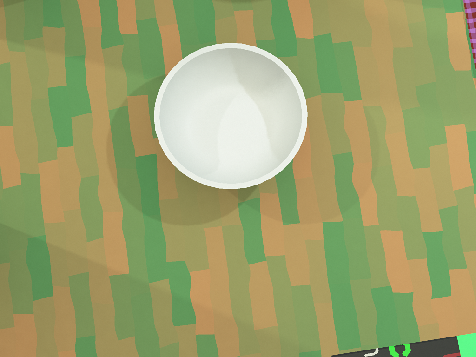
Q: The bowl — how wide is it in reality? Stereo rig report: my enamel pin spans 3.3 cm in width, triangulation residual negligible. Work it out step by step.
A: Depth ≈ 96.1 cm
Endpoints: (155, 124), (306, 107)
Span in the image = √((306 - 155)² + (124 - 107)²) = 152 px
Focal length ≈ 1760 px
Physical span = depth · span in the image / focal length = 96.1 · 152 / 1760 = 8.3 cm
